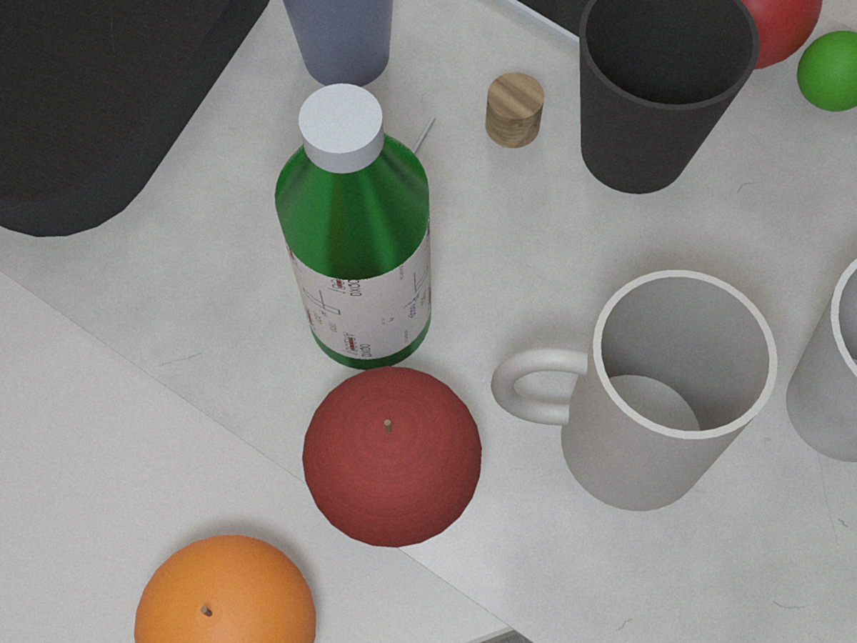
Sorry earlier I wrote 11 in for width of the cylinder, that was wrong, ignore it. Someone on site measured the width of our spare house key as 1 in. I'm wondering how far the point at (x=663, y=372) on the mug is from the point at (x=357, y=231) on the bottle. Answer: 7 in
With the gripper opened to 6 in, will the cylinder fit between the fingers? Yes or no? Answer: Yes
